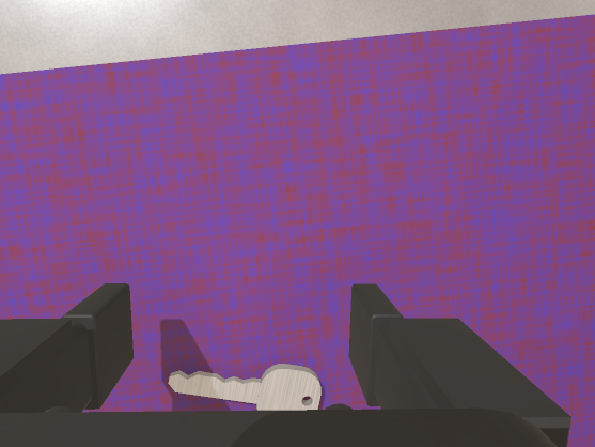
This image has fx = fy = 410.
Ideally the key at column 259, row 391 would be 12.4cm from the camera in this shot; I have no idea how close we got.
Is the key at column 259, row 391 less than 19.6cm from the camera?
yep
